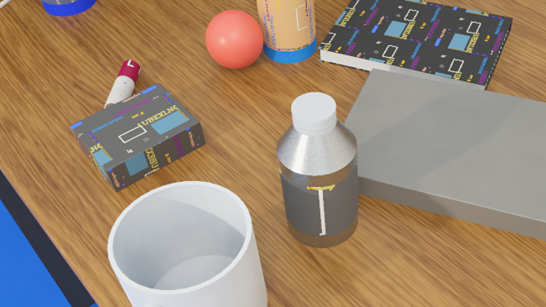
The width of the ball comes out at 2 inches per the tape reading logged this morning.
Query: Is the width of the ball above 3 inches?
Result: No.
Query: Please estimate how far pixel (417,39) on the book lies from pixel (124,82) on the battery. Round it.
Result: 11 inches.
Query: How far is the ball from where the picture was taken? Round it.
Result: 22 inches.
